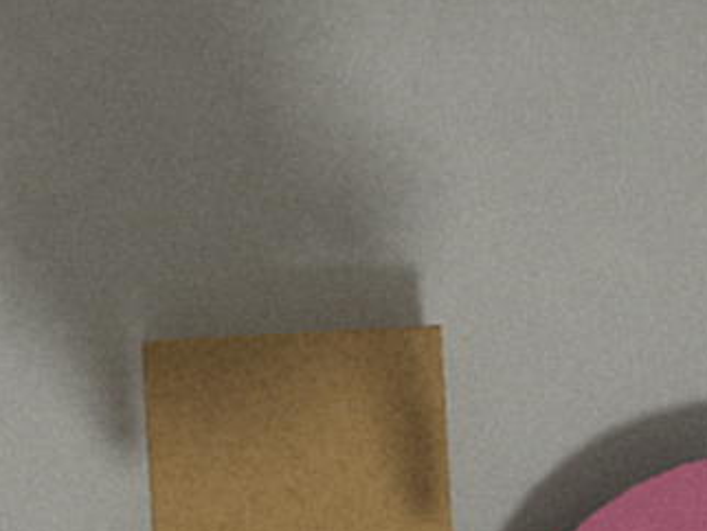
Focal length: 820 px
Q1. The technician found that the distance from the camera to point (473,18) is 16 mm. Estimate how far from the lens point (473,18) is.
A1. It looks closer to 216 mm, so I'd double-check that 16 mm.

